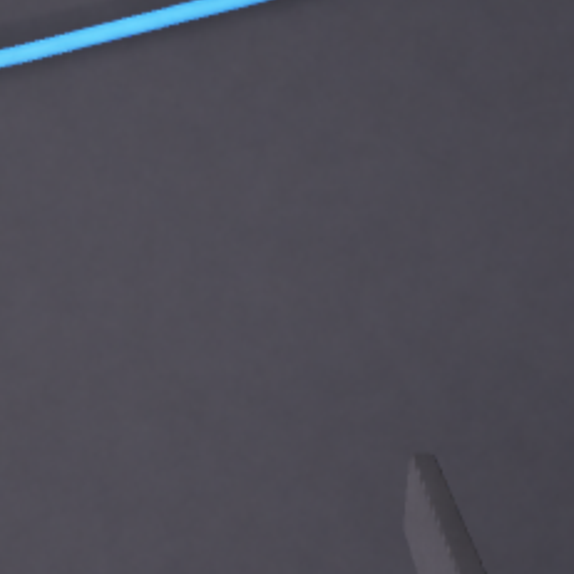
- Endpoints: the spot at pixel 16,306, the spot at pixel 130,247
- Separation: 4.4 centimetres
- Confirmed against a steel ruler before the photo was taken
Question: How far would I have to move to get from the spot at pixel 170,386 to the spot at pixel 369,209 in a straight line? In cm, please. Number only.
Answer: 8.8

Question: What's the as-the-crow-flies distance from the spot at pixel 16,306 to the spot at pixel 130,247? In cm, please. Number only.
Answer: 4.4

